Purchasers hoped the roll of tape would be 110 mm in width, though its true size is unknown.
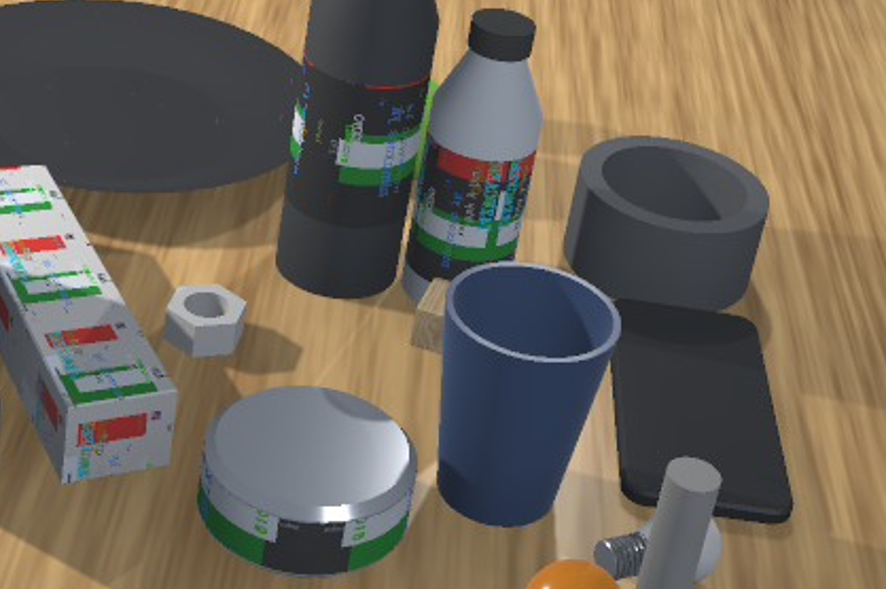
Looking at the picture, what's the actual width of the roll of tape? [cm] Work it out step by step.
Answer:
Distance from the camera: about 95.3 cm
Edges: (571, 203), (757, 244)
Size in the image = sqrt((757 - 571)^2 + (244 - 203)^2) = 190 px
Focal length: about 1900 px
Actual size = distance from the camera * size in the image / focal length = 95.3 * 190 / 1900 = 9.5 cm
